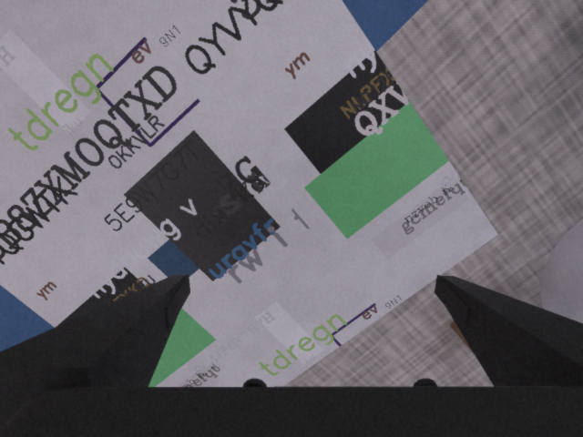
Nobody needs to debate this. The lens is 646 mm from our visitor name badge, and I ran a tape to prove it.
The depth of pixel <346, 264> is 164 mm.
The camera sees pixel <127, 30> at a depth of 130 mm.
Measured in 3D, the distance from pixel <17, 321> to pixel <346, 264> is 175 mm.
